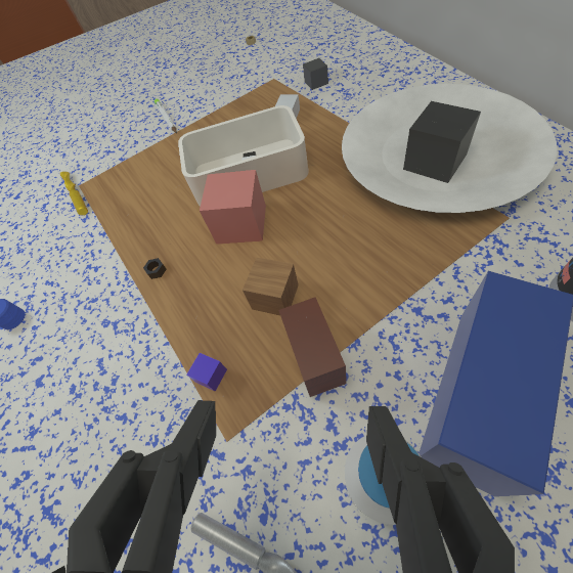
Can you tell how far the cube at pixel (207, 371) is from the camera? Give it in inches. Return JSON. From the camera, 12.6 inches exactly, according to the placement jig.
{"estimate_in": 12.6}
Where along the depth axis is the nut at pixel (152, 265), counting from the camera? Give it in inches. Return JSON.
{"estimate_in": 16.7}
